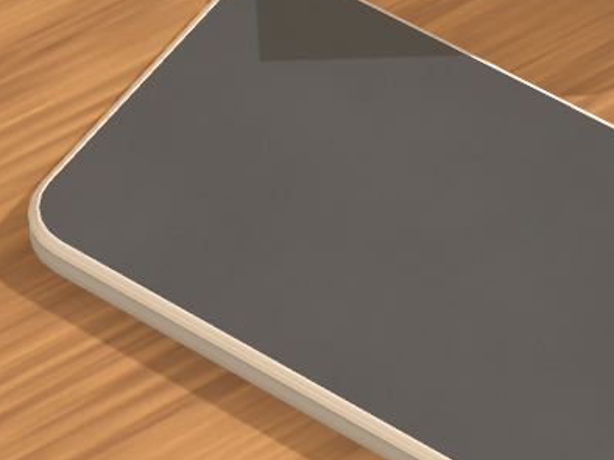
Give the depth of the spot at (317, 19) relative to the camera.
0.518 metres
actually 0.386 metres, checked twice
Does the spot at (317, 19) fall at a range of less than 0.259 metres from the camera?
no
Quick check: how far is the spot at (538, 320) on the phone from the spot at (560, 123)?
0.031 metres
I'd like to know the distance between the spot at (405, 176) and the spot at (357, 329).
0.025 metres
